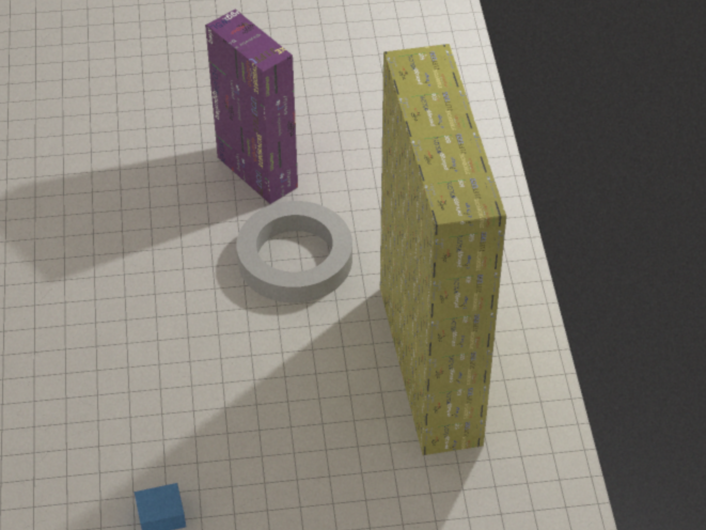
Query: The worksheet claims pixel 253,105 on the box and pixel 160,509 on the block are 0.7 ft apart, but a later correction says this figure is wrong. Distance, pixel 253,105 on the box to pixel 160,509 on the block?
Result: 1.4 ft
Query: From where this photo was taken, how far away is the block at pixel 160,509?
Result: 4.7 ft
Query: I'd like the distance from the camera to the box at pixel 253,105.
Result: 5.3 ft
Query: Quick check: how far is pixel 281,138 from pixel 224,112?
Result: 0.2 ft
